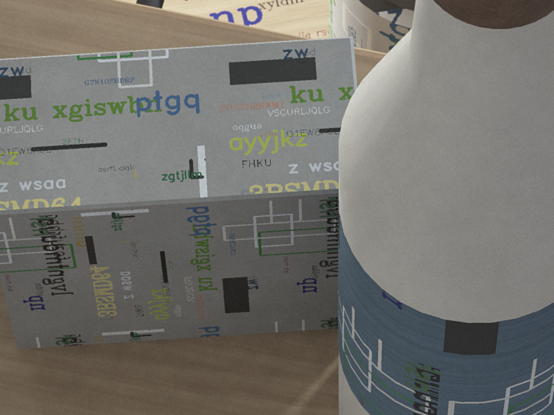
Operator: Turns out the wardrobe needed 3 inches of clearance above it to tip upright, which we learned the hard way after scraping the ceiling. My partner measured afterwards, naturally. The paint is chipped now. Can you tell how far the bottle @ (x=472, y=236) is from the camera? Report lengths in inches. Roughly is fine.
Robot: 23 inches
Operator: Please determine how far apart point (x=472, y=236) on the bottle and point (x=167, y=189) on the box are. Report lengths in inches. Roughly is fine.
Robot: 4 inches
